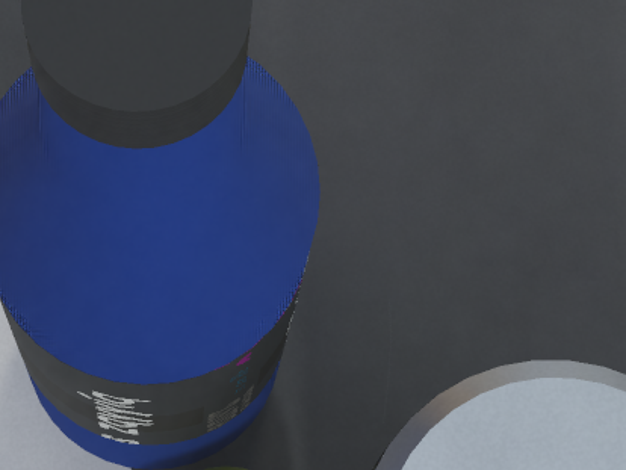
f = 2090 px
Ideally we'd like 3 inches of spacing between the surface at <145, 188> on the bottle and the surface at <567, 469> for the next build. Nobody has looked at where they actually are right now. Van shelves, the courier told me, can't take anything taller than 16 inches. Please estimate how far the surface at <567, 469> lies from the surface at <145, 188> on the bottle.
Somewhere around 4.6 inches.
